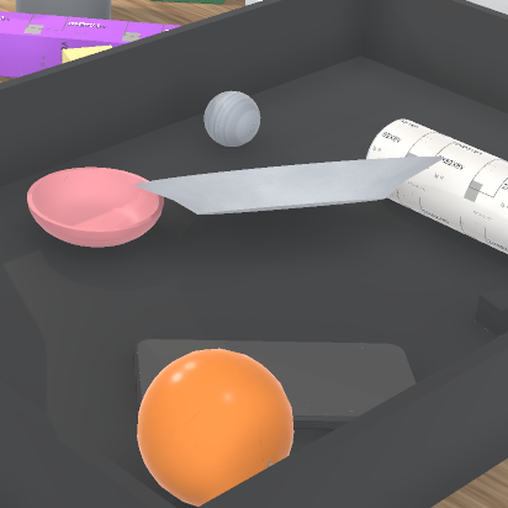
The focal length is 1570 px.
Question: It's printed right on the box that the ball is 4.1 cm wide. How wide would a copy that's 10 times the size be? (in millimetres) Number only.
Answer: 410

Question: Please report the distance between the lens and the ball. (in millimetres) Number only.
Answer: 1166

